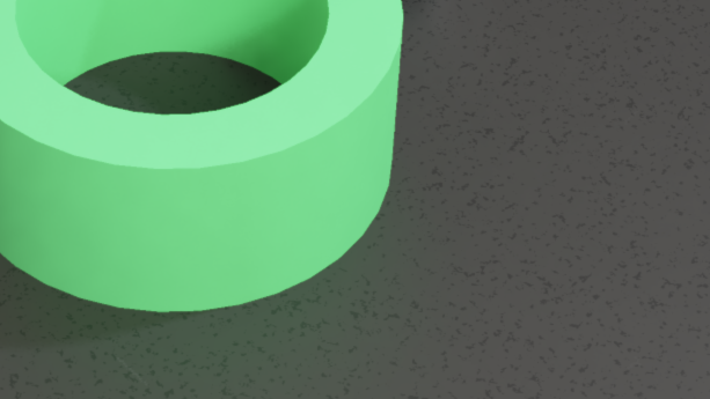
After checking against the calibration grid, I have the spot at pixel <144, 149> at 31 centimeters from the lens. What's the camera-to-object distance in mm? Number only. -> 310
